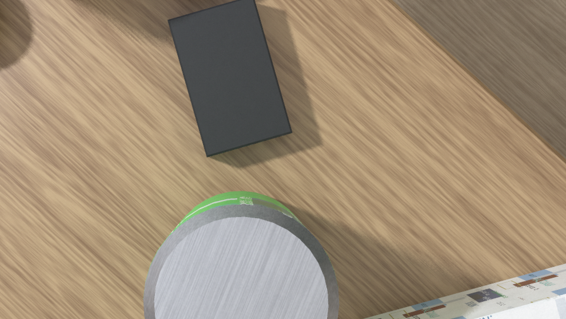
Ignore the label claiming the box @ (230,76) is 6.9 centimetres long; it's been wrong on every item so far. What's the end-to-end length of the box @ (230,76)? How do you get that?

Distance ≈ 41.7 cm
Opposite edges: (210, 7), (249, 145)
Size in the image = √((249 − 210)² + (145 − 7)²) = 143 px
Focal length ≈ 960 px
Physical size = distance × size in the image / focal length = 41.7 × 143 / 960 = 6.2 cm
